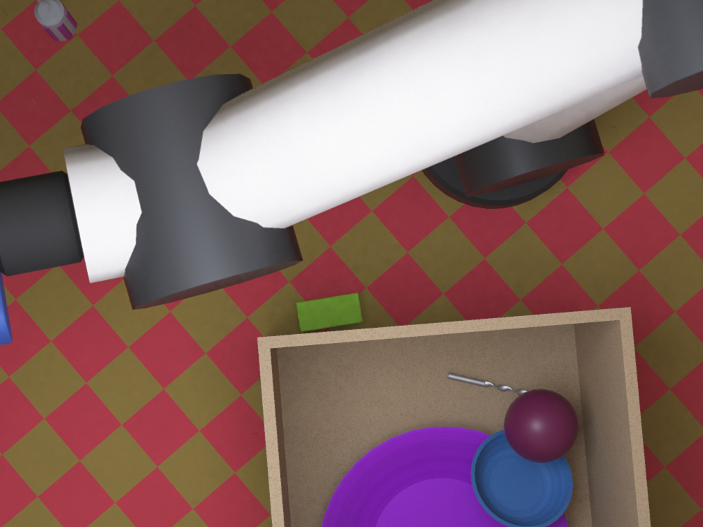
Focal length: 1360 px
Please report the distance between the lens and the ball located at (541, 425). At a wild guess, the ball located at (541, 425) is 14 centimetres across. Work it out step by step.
Real size ≈ 5.5 cm
Edge pixels: (504, 426), (578, 426)
Apparent size = 578 − 504 = 74 px
Depth = focal length × real size / apparent size = 1360 × 5.5 / 74 = 101.1 cm
